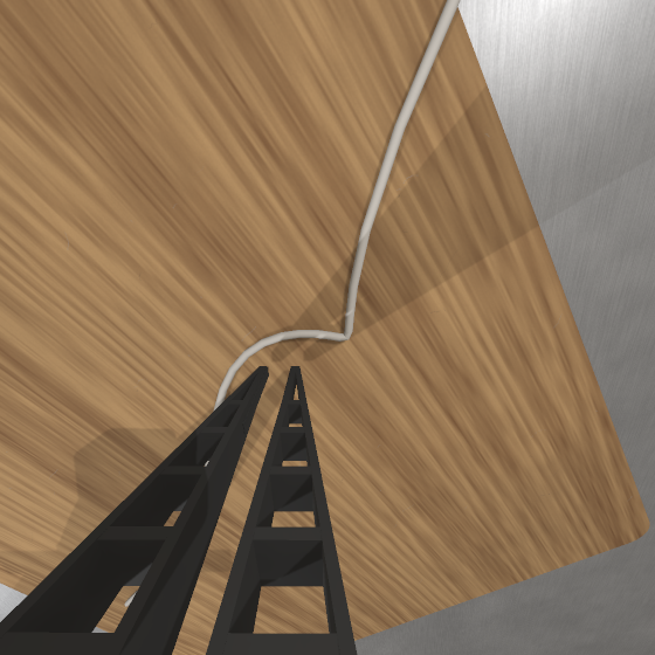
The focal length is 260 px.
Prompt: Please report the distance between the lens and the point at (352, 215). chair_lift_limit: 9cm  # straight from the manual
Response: Maybe 10cm.

